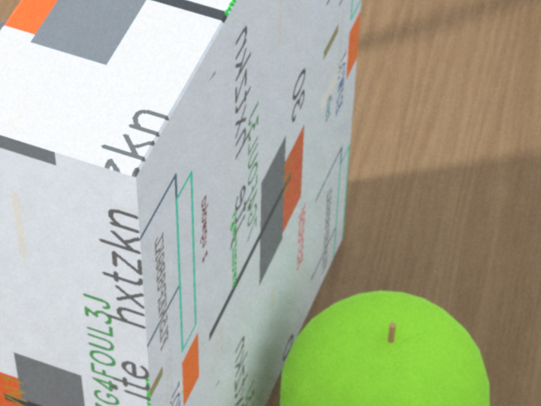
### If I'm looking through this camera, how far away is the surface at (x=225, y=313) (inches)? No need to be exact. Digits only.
25

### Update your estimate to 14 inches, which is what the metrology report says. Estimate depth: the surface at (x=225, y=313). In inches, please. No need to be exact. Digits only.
14

